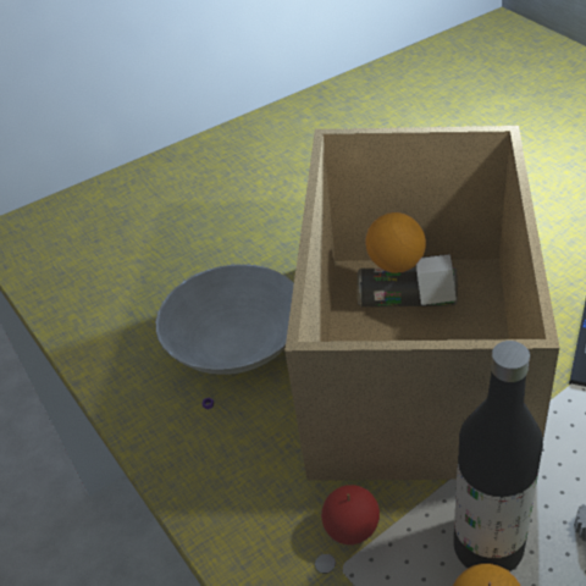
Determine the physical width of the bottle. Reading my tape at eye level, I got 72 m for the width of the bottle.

Roughly 72 mm. The 72 m figure must have the wrong number or unit.

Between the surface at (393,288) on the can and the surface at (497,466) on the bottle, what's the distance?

416 mm.

